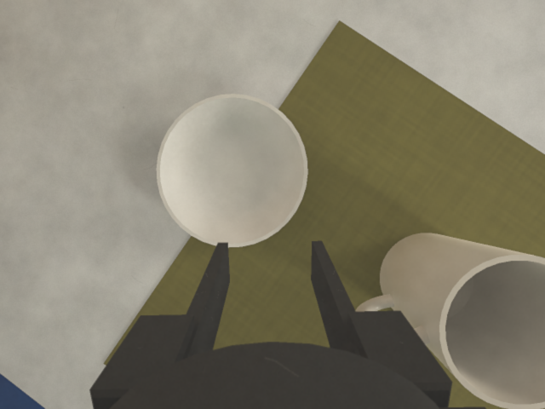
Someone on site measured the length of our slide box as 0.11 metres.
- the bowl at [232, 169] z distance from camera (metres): 0.27
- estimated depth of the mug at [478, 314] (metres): 0.23
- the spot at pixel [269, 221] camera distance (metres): 0.25
